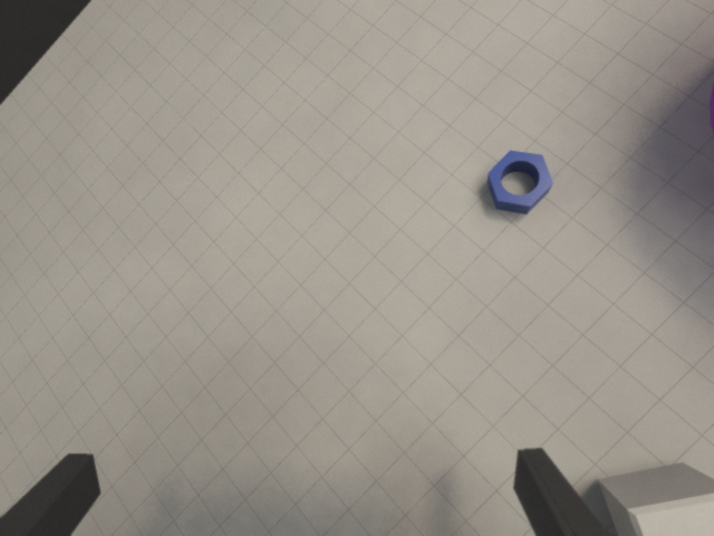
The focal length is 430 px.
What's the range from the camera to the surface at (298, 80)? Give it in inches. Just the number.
7.6

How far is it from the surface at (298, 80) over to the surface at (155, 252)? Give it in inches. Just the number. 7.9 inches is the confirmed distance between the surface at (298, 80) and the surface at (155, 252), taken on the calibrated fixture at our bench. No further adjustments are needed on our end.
7.9

